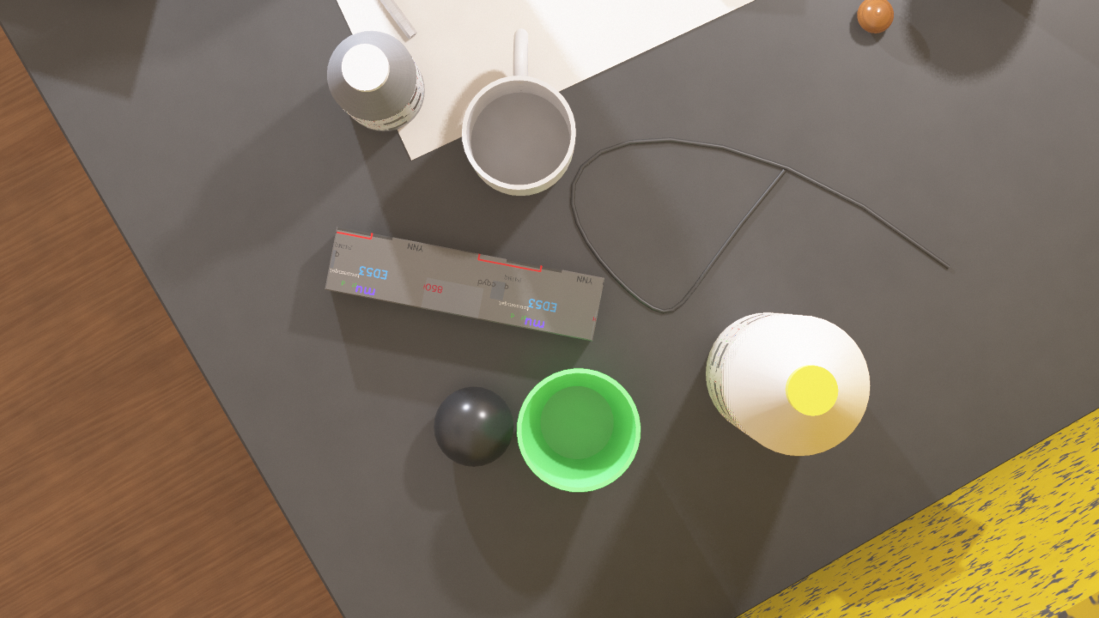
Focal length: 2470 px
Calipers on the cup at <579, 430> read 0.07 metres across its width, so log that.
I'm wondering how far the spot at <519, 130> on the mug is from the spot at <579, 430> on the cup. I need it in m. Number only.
0.18
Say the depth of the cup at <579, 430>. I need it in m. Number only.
1.48
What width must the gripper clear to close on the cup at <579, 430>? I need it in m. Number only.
0.07
